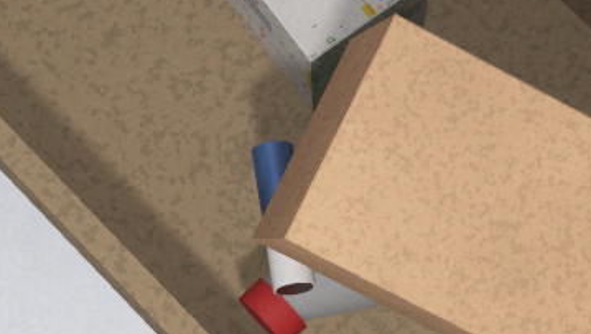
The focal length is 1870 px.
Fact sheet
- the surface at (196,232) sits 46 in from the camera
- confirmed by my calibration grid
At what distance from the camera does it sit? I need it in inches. 46 in
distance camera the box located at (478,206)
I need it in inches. 37.8 in
